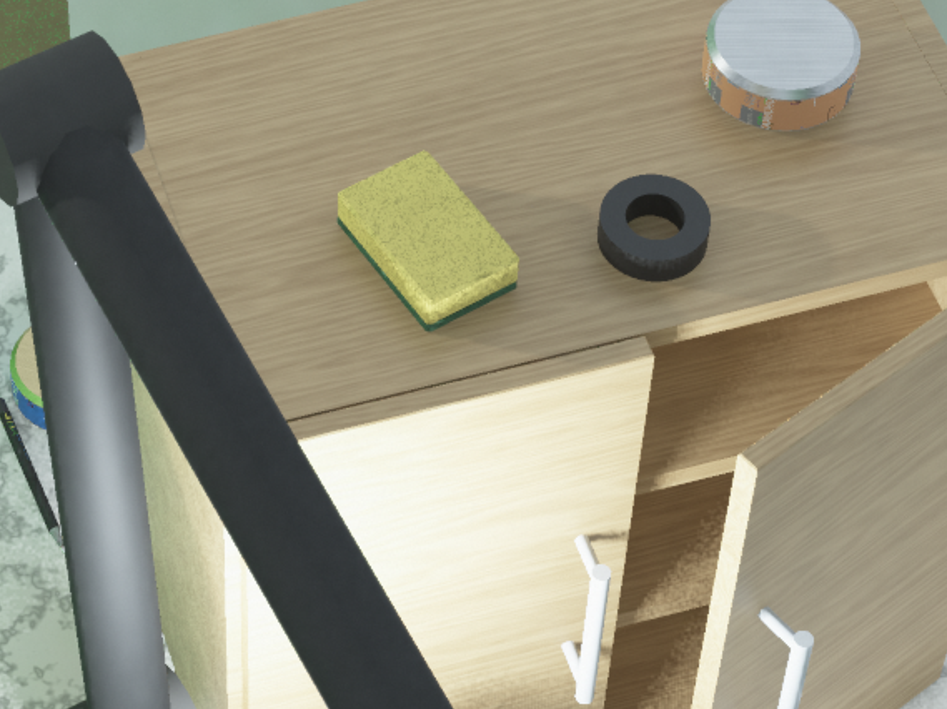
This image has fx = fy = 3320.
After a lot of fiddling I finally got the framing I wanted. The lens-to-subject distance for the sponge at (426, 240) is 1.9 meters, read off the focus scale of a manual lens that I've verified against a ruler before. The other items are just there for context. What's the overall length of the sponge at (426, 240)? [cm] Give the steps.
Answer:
Depth ≈ 190.0 cm (given)
Endpoints: (374, 175), (480, 305)
Apparent span = √((480 - 374)² + (305 - 175)²) = 168 px
Physical span = depth × apparent span / focal length = 190.0 × 168 / 3320 = 9.6 cm
